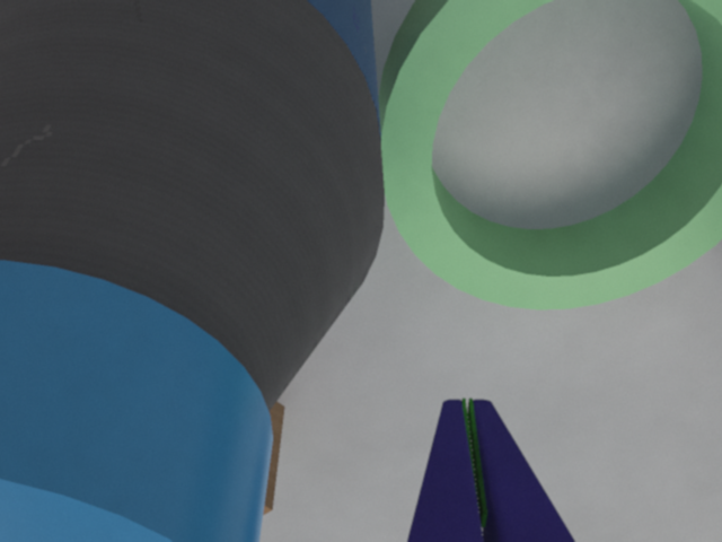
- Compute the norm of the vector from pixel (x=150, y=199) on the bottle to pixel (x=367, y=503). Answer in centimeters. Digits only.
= 26.2
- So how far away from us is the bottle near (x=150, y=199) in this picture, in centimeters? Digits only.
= 4.2
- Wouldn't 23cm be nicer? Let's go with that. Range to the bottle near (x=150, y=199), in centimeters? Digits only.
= 4.2
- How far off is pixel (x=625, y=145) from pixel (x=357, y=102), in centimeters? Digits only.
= 13.2
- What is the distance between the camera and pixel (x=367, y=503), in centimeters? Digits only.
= 27.8
